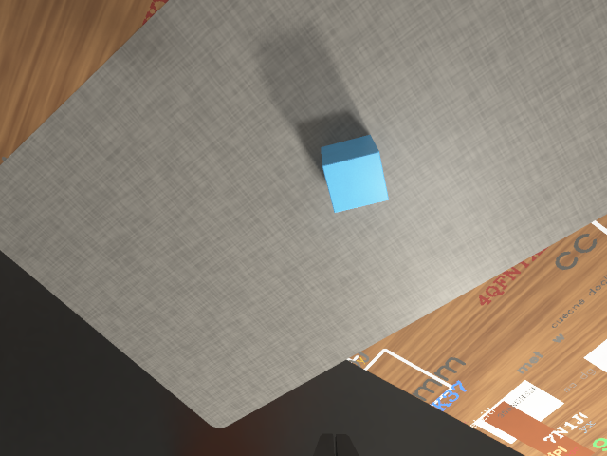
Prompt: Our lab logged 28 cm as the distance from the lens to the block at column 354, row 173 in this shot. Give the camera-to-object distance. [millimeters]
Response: 280 mm

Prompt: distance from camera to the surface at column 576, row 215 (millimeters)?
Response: 341 mm

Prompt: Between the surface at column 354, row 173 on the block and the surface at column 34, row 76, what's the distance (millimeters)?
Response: 237 mm

